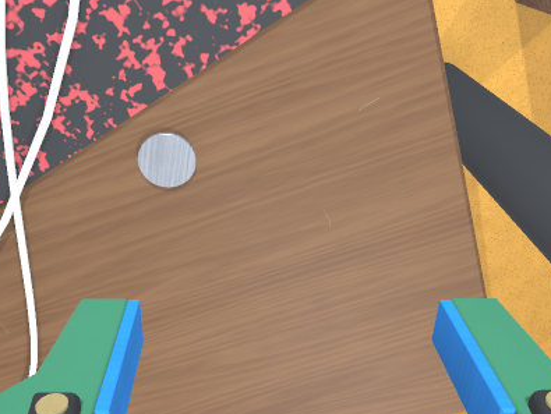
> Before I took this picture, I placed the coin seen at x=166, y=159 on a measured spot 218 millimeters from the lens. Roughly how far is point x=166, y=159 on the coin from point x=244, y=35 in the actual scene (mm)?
55 millimeters.
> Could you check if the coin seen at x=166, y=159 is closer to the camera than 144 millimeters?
No.
